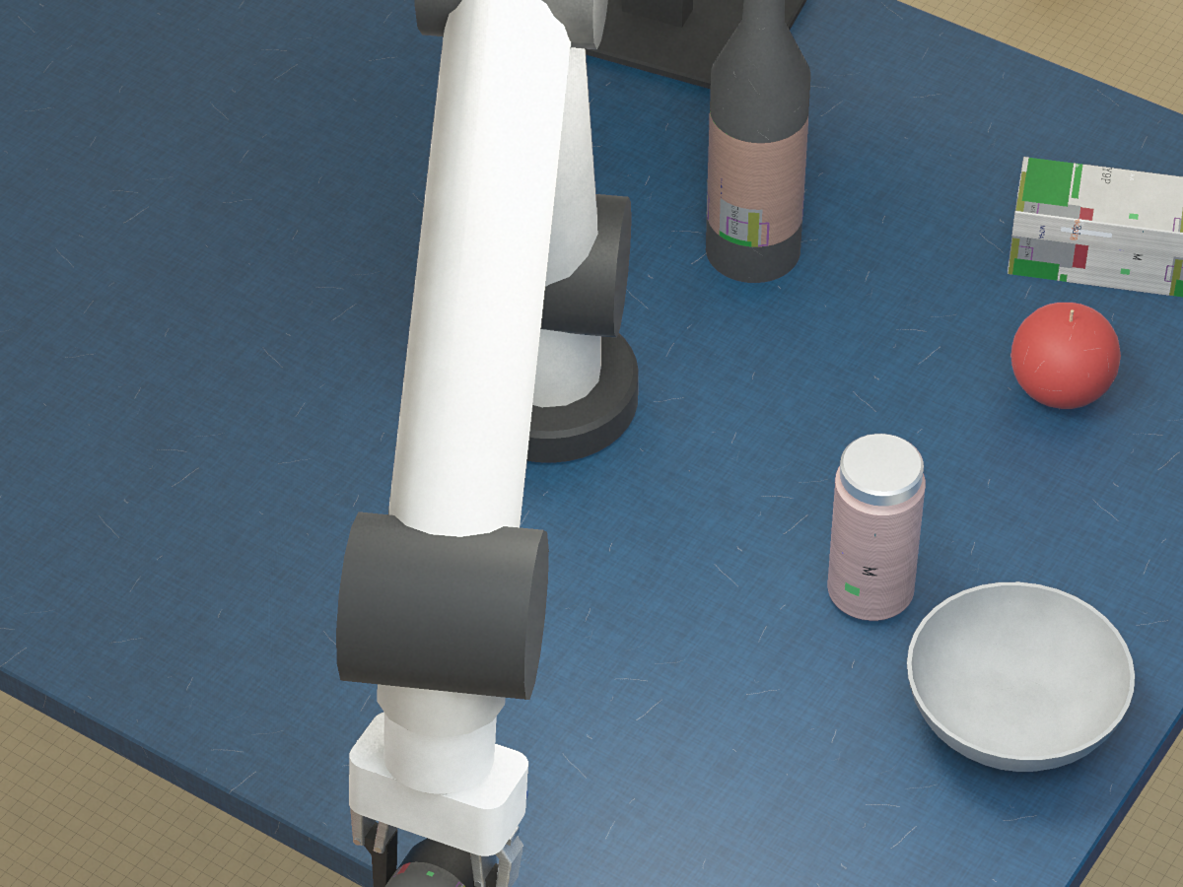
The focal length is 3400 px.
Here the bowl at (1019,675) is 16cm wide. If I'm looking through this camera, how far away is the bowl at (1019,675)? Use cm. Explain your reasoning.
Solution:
True span = 16.0 cm (as stated)
Endpoints: (908, 677), (1134, 677)
Apparent span = 1134 − 908 = 226 px
Distance from the camera = focal length × true span ÷ apparent span = 3400 × 16.0 ÷ 226 = 240.7 cm
